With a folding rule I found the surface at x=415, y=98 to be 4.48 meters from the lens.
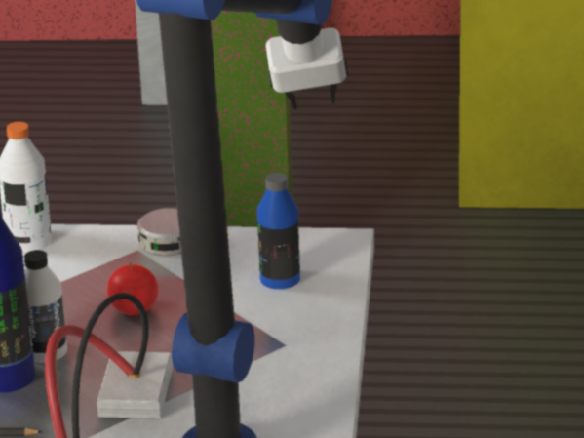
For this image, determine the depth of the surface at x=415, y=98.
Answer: 4.48 meters
